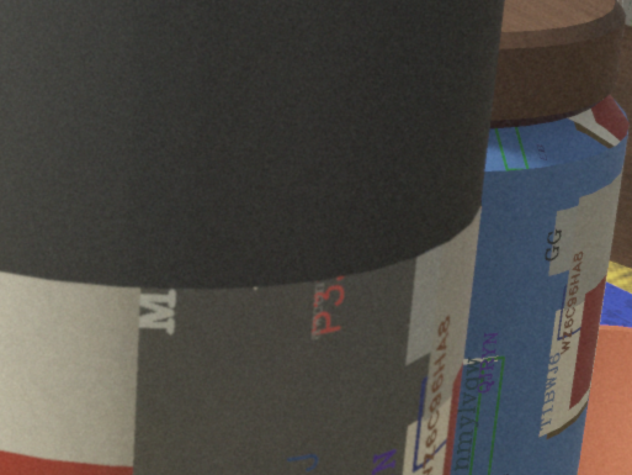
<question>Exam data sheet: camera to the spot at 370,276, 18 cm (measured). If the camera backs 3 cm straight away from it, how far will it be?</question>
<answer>21 cm</answer>
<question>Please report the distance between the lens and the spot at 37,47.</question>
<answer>16.4 cm</answer>
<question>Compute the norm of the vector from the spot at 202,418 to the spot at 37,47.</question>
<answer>3.9 cm</answer>
